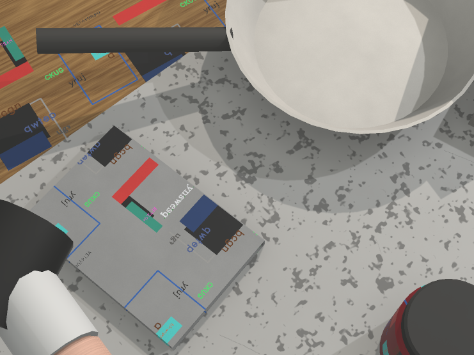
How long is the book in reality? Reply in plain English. Roughly 174mm at its longest.
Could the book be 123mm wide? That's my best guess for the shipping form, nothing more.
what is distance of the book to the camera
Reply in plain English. Close to 665mm.
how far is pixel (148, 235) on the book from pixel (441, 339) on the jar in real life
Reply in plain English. About 259mm, straight-line.
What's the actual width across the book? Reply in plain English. The book: about 119mm.
